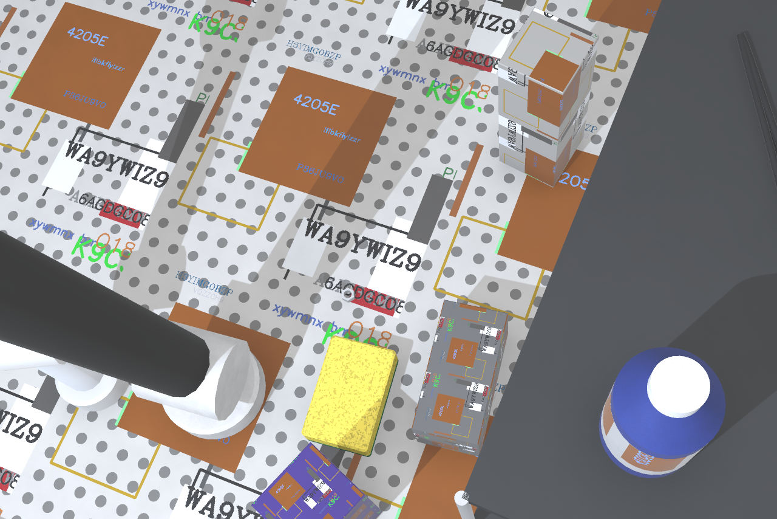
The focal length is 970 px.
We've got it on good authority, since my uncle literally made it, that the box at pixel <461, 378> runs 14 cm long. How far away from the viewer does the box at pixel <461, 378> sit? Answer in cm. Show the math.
True size ≈ 14.0 cm, as given
Edges: (444, 448), (478, 307)
Size in the image = √((478 − 444)² + (448 − 307)²) = 145 px
Distance = focal length × true size / size in the image = 970 × 14.0 / 145 = 93.7 cm
